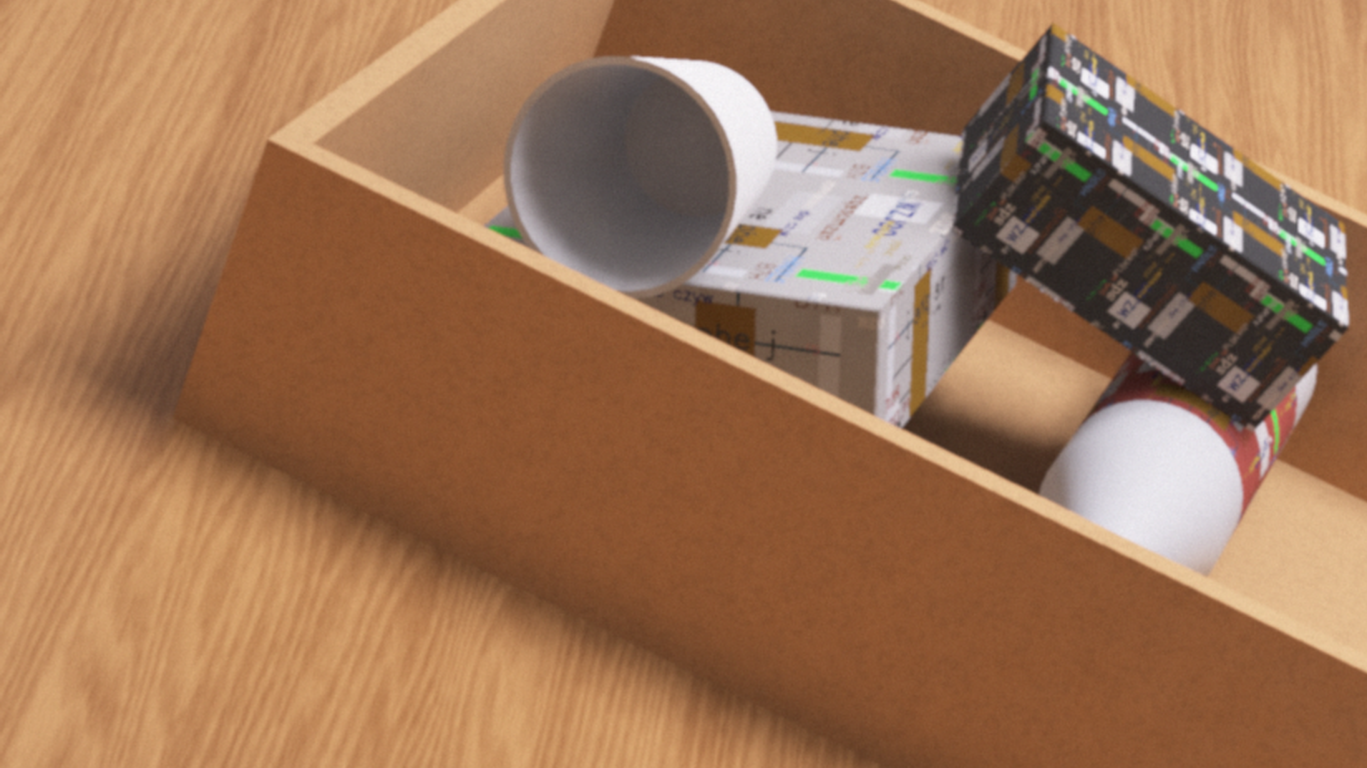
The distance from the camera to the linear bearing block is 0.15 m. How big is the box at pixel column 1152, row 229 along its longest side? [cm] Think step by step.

Depth ≈ 184.0 cm
Endpoints: (979, 110), (1326, 351)
Size in the image = √((1326 − 979)² + (351 − 110)²) = 422 px
Focal length ≈ 4580 px
Real size = depth × size in the image ÷ focal length = 184.0 × 422 ÷ 4580 = 17.0 cm
